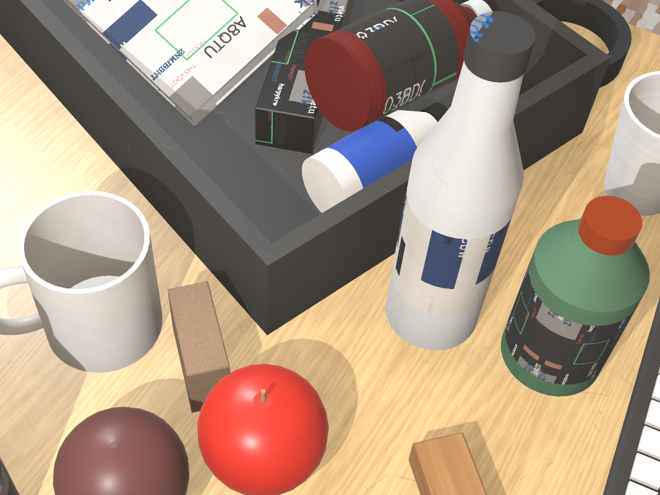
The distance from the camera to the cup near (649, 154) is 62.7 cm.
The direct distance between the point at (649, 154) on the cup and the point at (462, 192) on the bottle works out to 20 cm.
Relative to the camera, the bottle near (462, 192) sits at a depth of 48.8 cm.
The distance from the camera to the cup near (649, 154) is 62.7 cm.
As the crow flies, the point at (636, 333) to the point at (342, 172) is 21.7 cm.
